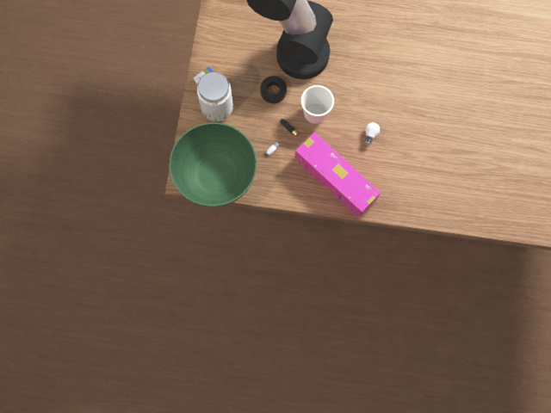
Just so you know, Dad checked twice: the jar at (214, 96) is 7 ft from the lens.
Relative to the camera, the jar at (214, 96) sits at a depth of 7 ft.
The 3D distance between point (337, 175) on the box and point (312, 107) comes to 1 ft.
